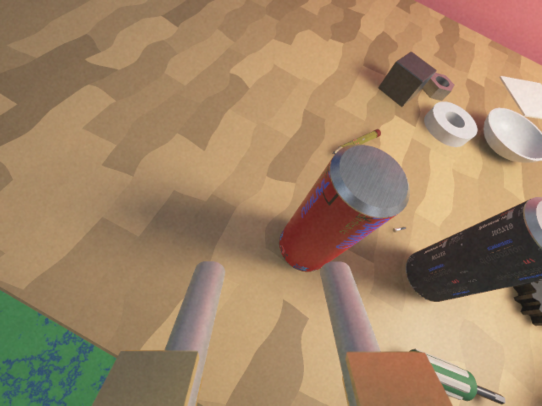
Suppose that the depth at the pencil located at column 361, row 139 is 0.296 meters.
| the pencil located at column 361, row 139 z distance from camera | 0.296 meters. |
